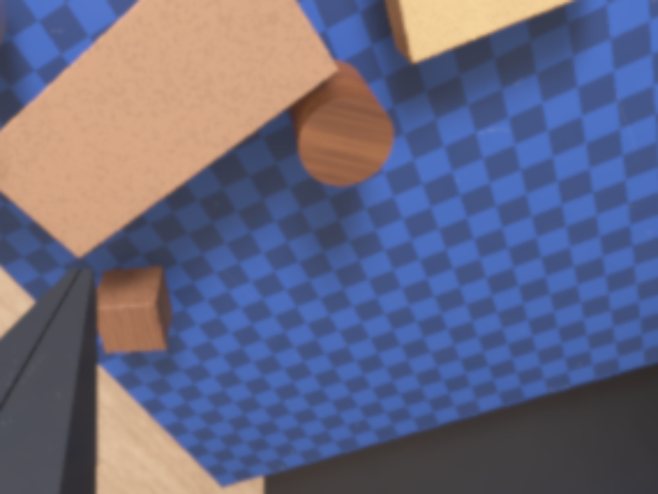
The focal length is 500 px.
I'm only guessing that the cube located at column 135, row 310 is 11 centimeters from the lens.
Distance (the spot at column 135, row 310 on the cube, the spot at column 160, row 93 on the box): 15.3 centimeters
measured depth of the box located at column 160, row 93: 21.7 centimeters
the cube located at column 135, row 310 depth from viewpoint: 30.8 centimeters
